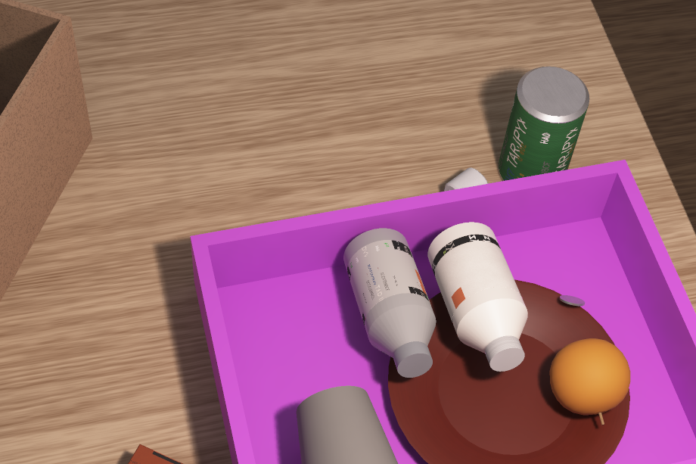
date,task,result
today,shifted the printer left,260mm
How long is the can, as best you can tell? The true length of the can, not its pixel size, is 104mm.
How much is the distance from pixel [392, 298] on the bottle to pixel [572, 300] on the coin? Taking depth into account, pixel [392, 298] on the bottle and pixel [572, 300] on the coin are 173mm apart.
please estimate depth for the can The can is at a depth of 1137mm.
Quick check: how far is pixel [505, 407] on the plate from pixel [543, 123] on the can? Between pixel [505, 407] on the plate and pixel [543, 123] on the can, the distance is 252mm.
